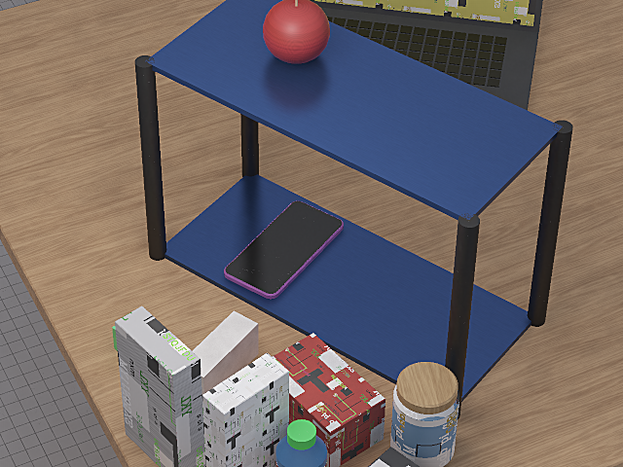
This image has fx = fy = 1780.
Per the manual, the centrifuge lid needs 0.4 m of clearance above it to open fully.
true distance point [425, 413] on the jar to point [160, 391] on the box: 0.3 m
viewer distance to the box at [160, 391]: 1.8 m
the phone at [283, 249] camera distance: 2.2 m
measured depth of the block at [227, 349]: 2 m
